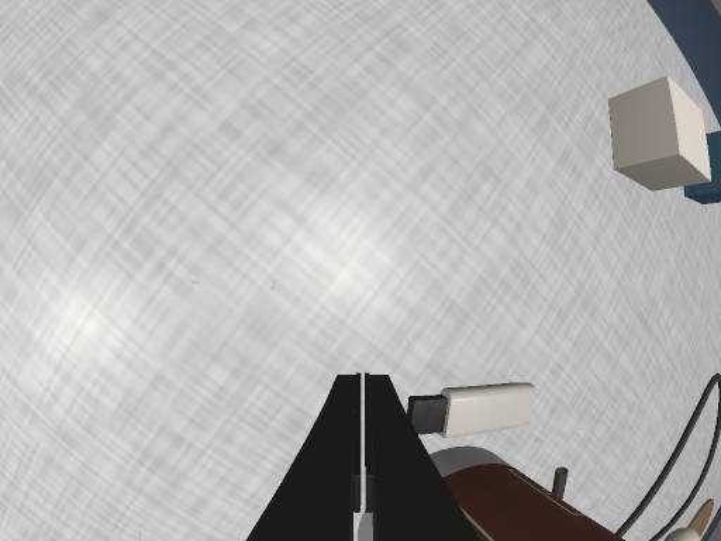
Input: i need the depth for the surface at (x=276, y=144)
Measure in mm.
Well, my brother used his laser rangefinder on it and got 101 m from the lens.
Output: 101 m can't be right. It looks like about 101 millimetres.
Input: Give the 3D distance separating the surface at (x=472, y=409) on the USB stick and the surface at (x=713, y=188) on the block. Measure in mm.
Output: 199 millimetres.
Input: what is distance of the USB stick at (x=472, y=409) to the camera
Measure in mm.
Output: 110 millimetres.
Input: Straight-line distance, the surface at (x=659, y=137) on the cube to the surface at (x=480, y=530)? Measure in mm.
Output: 161 millimetres.
